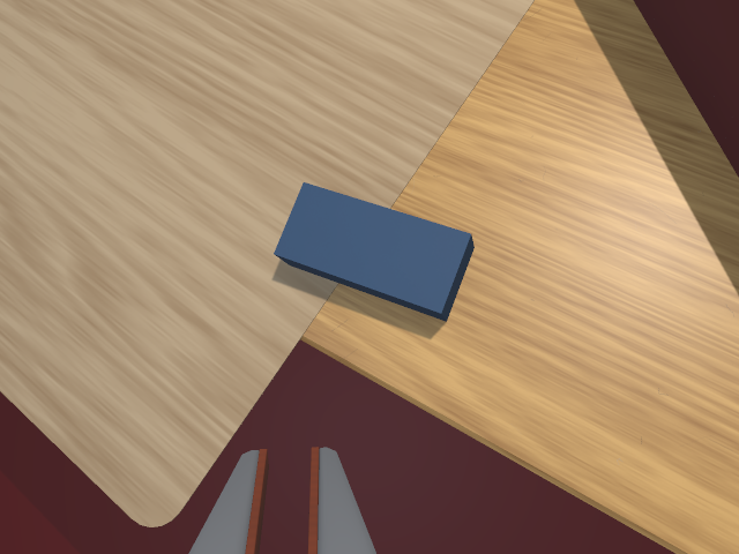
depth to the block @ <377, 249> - 0.232 m.
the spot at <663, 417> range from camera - 0.217 m.
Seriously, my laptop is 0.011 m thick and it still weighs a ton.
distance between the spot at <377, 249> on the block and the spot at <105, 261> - 0.129 m.
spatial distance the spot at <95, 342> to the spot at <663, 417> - 0.225 m.
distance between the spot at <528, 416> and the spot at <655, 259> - 0.072 m.
